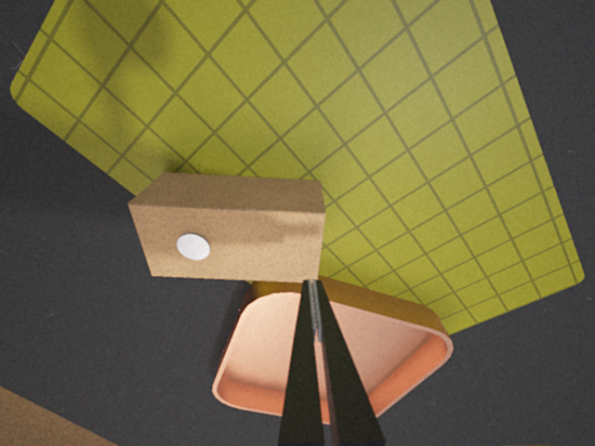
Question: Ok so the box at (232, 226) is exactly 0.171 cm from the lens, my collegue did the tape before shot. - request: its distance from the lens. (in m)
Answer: It looks closer to 0.171 m, so I'd double-check that 0.171 cm.

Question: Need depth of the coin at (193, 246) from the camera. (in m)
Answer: 0.178 m

